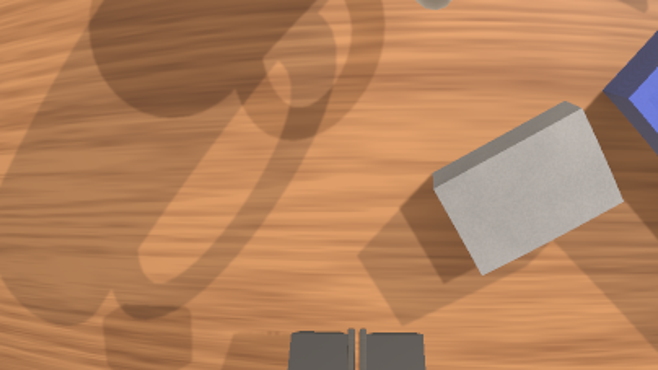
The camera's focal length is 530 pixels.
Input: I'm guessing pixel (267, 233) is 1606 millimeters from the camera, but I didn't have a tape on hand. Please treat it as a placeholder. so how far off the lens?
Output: Roughly 201 millimeters.
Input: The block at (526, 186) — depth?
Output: Roughly 157 millimeters.
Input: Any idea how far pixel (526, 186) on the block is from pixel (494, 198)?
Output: Roughly 11 millimeters.
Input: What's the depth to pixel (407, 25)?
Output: Roughly 172 millimeters.
